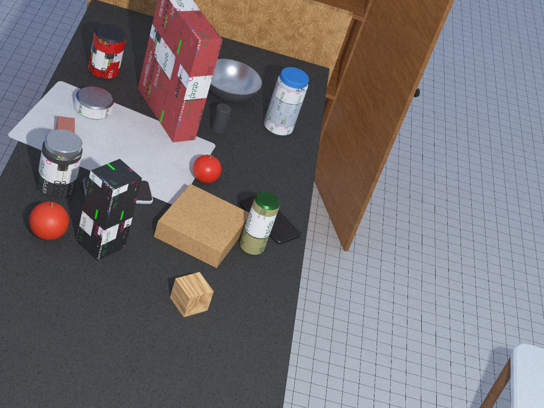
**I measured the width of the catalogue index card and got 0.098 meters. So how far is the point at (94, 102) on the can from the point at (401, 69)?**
A string stretched from the point at (94, 102) on the can to the point at (401, 69) would measure 1.12 meters.

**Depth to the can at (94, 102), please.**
The distance from the camera to the can at (94, 102) is 2.41 meters.

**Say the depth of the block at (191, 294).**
The block at (191, 294) sits 2.01 meters from the camera.

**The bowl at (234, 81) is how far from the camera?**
Seen from the camera, the bowl at (234, 81) lies at a depth of 2.67 meters.

